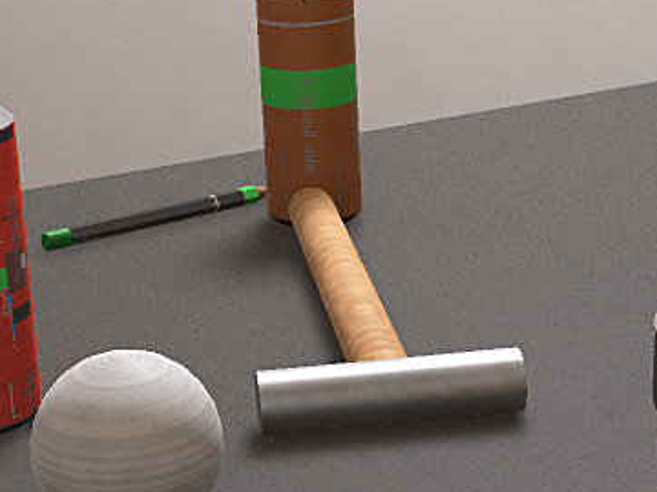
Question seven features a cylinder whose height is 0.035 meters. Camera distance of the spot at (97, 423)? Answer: 0.667 meters, roughly.
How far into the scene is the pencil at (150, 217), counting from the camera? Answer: Estimated at 1.063 meters.
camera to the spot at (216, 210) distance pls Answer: About 1.087 meters from the camera.
